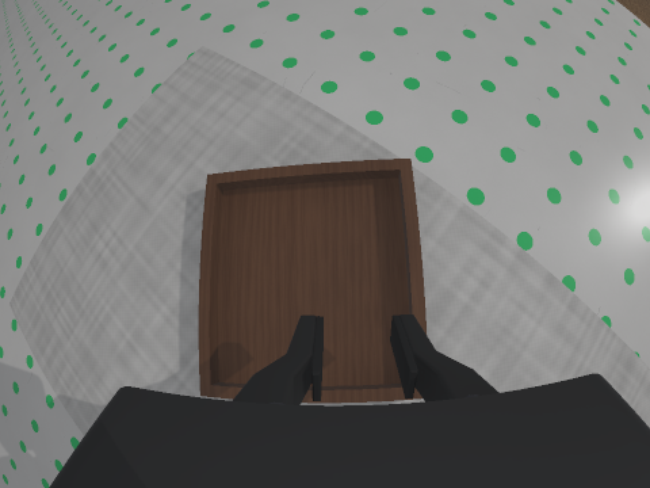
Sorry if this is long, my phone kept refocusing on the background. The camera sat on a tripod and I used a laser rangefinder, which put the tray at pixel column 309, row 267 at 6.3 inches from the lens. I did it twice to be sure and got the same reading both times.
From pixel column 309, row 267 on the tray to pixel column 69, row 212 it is 7.2 inches.
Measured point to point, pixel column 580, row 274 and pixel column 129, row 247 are 10.2 inches apart.
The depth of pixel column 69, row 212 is 7.6 inches.
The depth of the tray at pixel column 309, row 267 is 6.3 inches.
